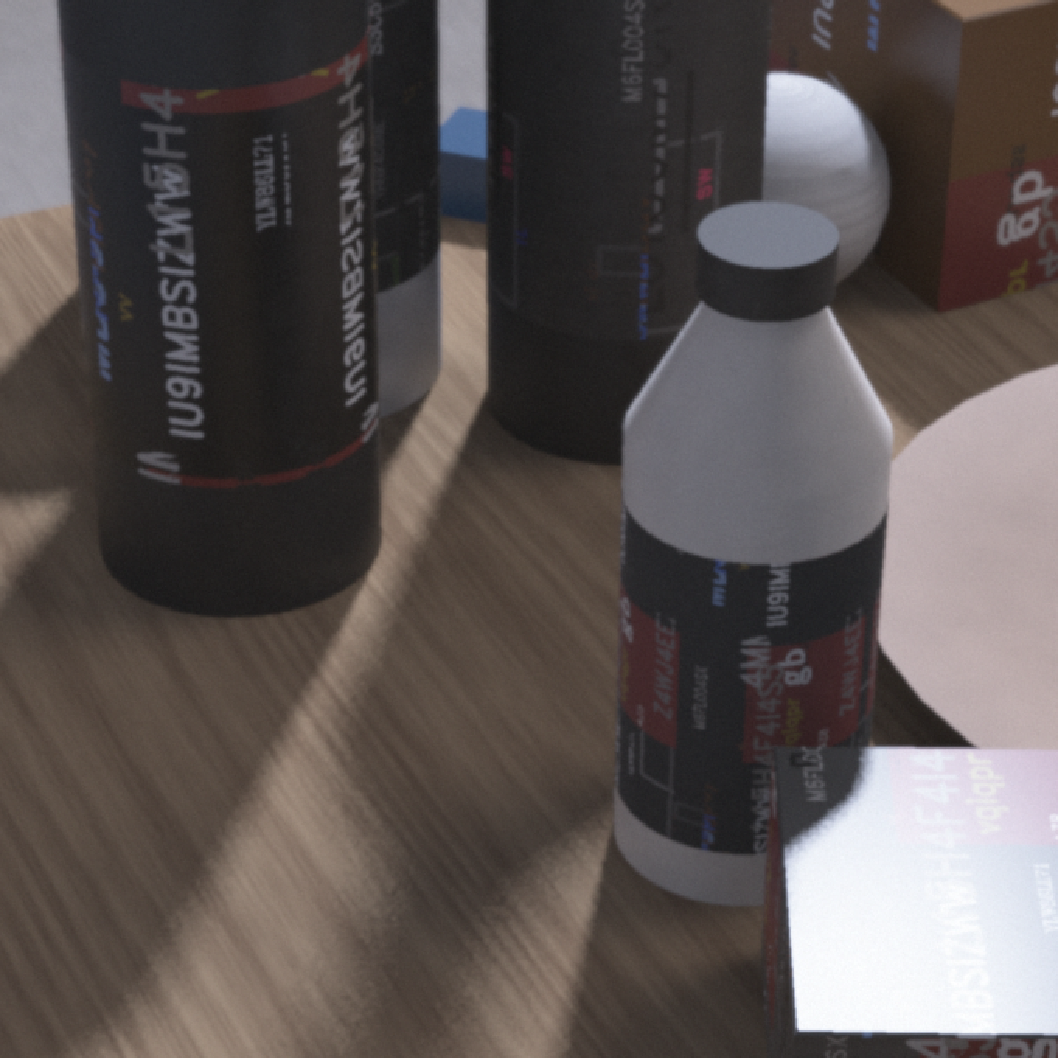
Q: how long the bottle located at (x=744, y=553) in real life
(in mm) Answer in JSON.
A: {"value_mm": 165}
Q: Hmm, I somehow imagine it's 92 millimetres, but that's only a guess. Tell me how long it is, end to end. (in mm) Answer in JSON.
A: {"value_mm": 165}
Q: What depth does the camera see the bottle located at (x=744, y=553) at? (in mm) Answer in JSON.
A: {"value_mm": 743}
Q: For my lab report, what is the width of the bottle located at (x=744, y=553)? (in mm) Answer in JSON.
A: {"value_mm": 58}
